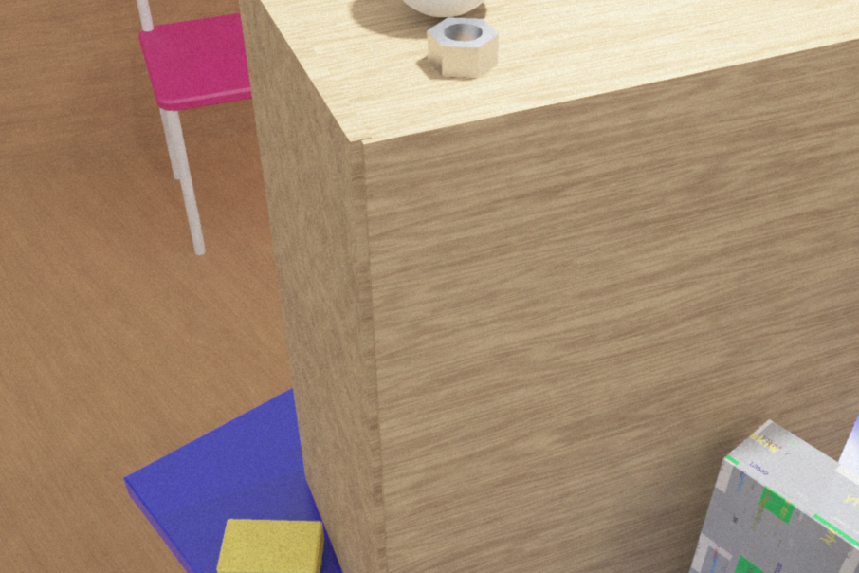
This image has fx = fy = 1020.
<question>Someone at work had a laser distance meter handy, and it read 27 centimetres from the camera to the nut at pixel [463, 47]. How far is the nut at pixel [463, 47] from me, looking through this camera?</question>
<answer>27 centimetres.</answer>
